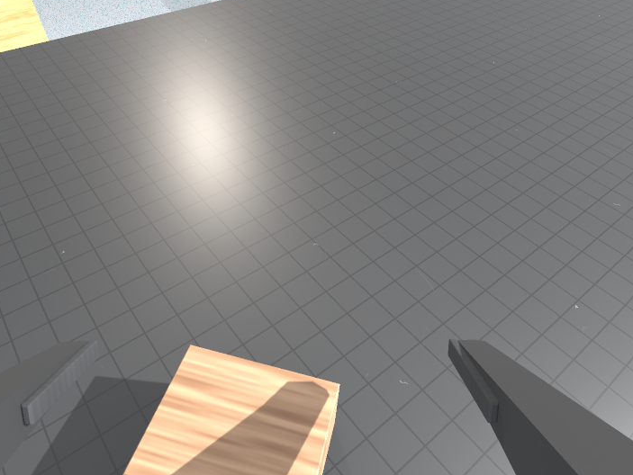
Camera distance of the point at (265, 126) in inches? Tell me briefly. Estimated at 10.7 inches.
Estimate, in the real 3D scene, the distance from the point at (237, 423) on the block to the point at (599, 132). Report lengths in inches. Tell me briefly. They're about 10.8 inches apart.
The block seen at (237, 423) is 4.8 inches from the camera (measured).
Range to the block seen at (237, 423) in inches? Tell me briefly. Depth: 4.8 inches.
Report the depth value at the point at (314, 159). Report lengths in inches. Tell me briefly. The depth is 9.9 inches.
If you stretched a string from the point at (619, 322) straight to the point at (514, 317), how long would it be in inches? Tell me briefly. Straight line: 1.7 inches.
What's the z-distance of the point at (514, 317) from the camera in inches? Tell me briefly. The camera is 7.2 inches from the point at (514, 317).
